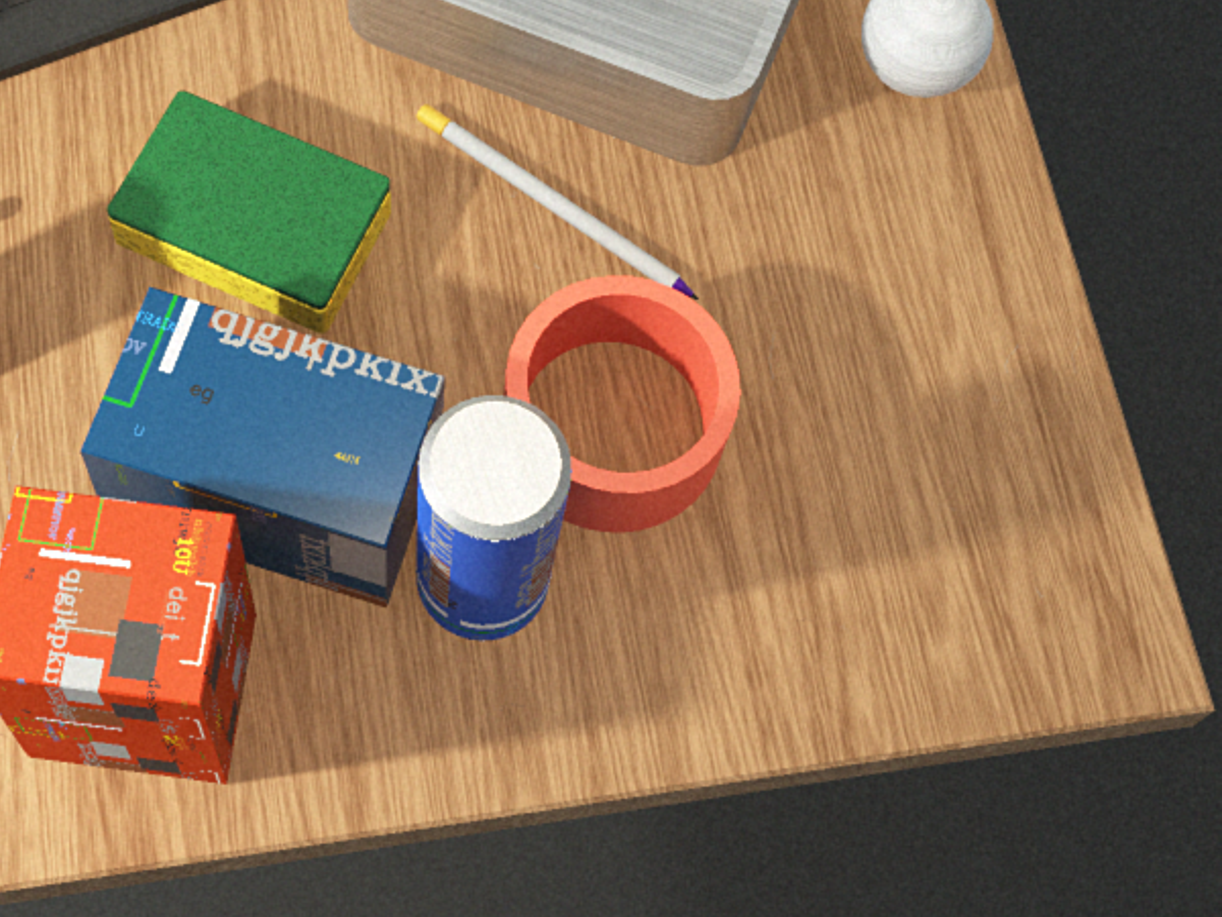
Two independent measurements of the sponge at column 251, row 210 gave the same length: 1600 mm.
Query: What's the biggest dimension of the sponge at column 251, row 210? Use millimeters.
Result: 1600 mm can't be right. It looks like about 105 mm.
